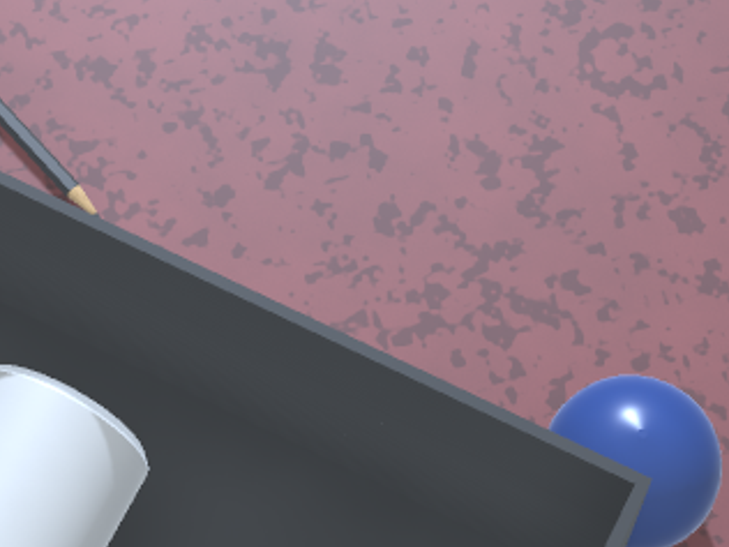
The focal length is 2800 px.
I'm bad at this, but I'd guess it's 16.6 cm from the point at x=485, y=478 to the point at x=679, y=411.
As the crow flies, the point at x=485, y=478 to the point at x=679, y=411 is 7.6 cm.
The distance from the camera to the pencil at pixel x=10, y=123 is 112 cm.
